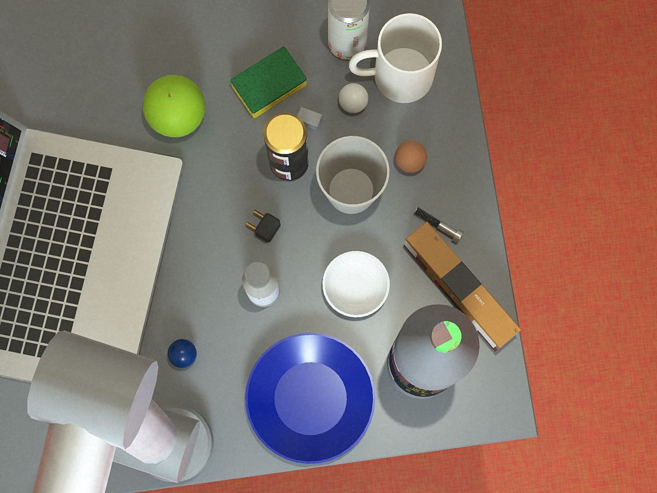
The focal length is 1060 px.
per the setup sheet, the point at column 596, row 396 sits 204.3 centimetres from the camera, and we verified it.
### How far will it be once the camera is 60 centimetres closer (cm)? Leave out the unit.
144.3

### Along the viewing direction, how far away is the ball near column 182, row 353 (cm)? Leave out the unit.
134.3

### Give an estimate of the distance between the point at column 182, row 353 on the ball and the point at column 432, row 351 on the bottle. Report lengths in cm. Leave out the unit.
38.3

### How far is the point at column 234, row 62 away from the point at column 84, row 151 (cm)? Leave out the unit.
23.7

